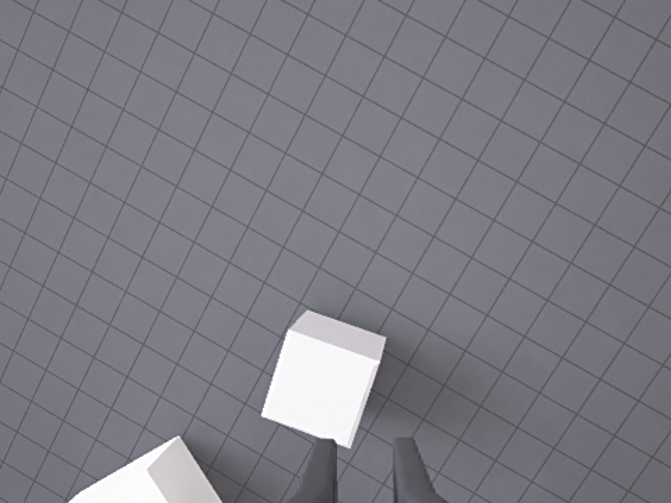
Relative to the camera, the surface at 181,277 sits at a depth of 0.181 metres.
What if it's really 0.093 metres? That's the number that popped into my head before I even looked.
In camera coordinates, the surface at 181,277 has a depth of 0.181 metres.
